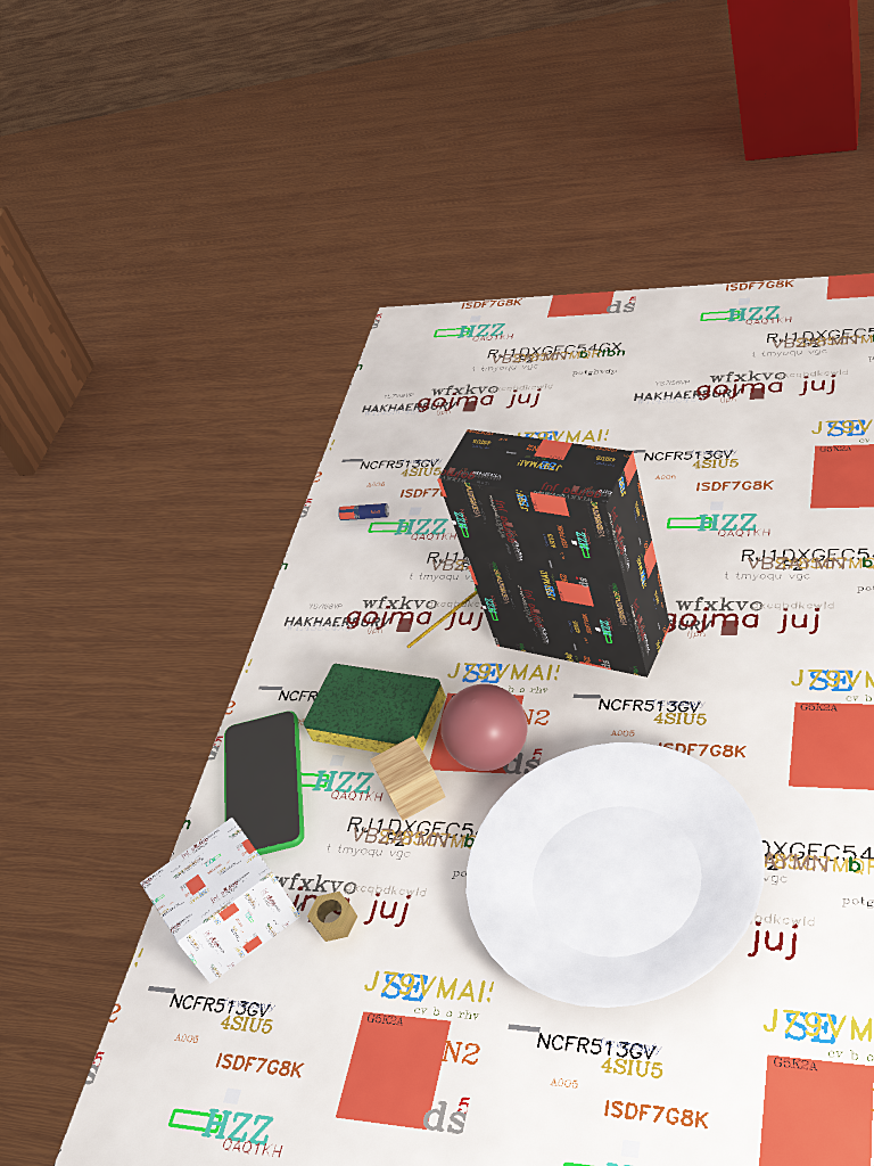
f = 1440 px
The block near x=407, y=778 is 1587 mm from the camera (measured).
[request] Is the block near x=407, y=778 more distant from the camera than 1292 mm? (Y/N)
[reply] Y
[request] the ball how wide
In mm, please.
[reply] around 93 mm
